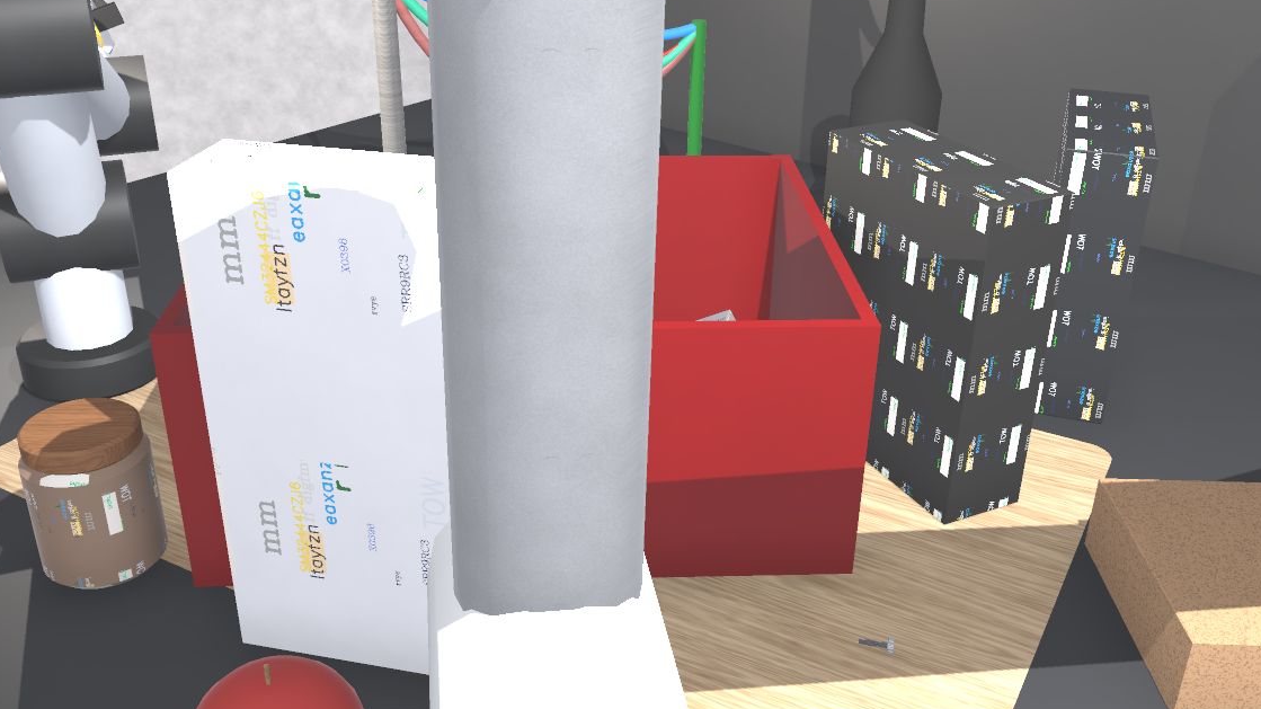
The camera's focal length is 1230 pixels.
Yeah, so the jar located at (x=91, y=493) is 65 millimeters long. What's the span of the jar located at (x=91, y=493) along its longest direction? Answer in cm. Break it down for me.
Actual size = 6.5 cm (given)
Answer: 6.5 cm
